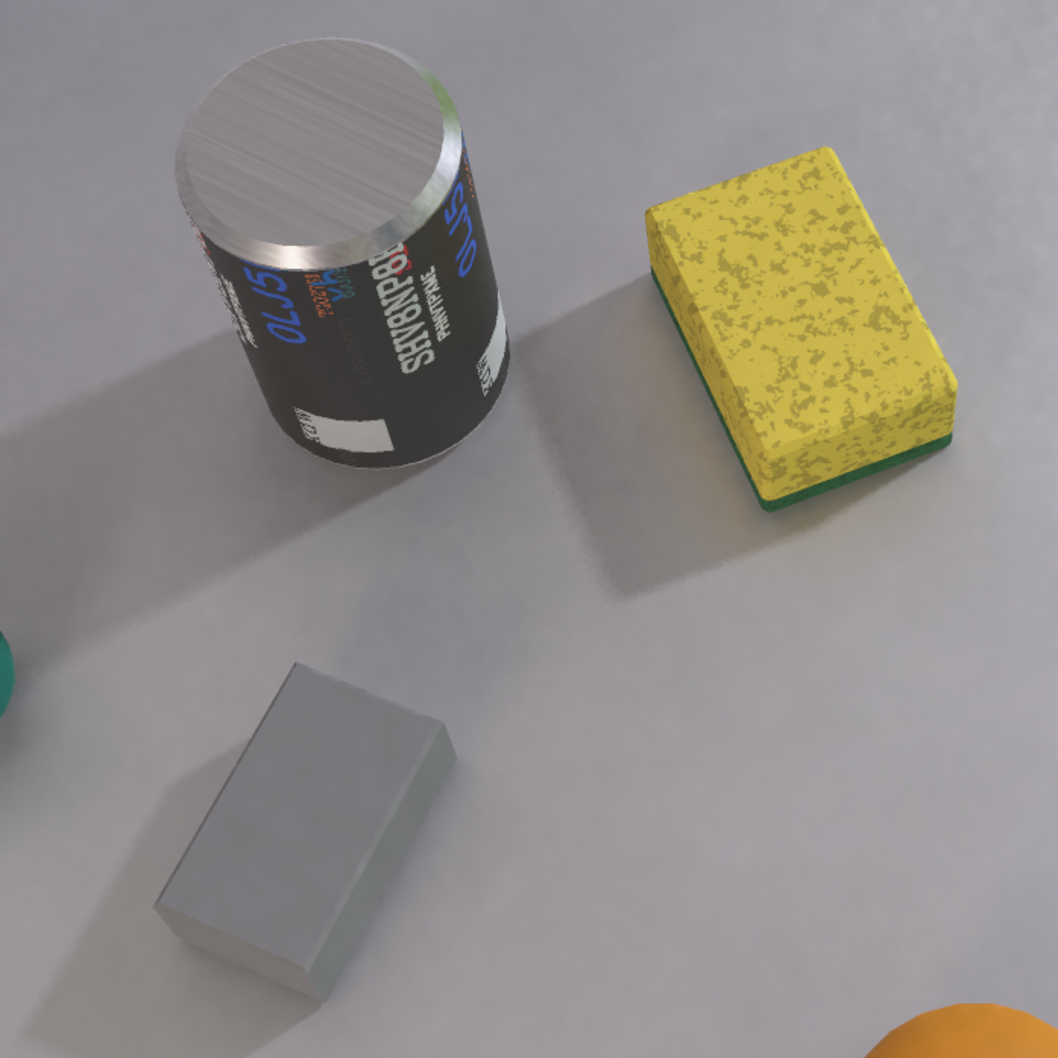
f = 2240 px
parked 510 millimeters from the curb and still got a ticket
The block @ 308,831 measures 50 millimeters across.
